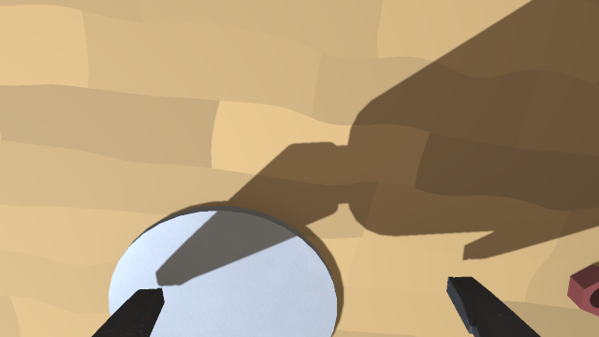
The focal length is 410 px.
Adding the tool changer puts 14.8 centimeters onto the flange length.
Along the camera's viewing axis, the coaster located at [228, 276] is 15.3 centimeters out.
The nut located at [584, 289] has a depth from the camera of 15.4 centimeters.
